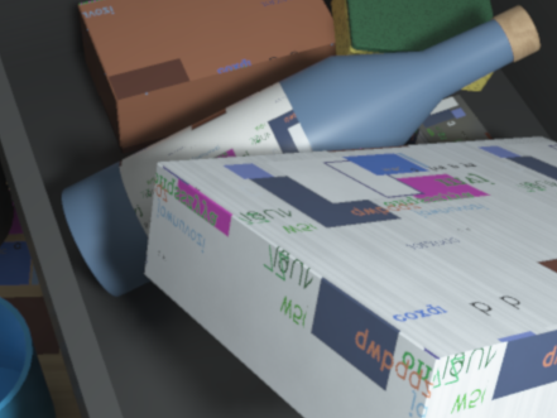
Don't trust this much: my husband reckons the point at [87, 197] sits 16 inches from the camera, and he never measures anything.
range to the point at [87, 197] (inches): 22.3
